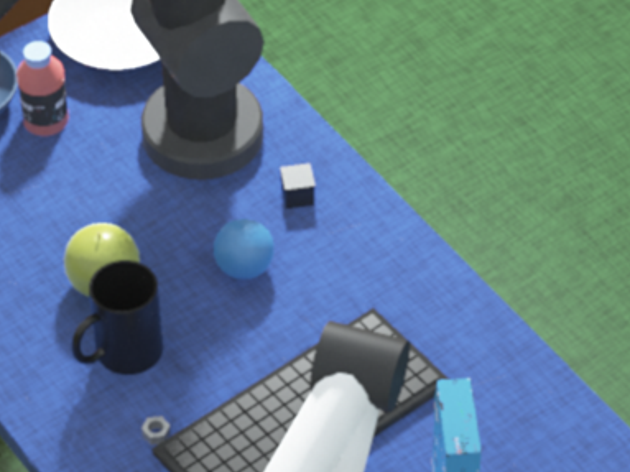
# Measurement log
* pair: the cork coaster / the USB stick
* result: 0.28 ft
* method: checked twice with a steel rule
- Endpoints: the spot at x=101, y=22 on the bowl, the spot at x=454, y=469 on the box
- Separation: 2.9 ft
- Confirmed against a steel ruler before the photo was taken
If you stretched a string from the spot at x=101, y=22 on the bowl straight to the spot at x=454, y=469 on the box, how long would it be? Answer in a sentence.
It comes to 2.9 ft.
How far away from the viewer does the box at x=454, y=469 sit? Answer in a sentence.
It's 7.8 ft away.
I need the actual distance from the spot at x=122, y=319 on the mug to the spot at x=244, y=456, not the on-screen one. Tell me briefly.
0.6 ft
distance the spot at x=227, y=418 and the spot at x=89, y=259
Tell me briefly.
0.8 ft
